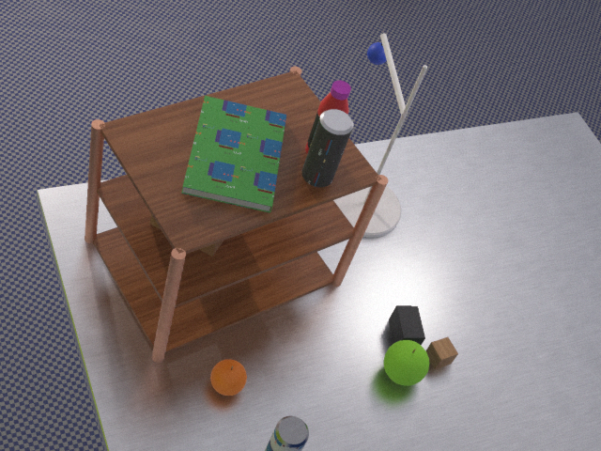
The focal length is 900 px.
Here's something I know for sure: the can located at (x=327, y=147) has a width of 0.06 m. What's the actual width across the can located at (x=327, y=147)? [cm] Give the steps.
Physical size: about 6.0 cm (as stated)
There's nothing to calculate: the width is 6.0 cm.
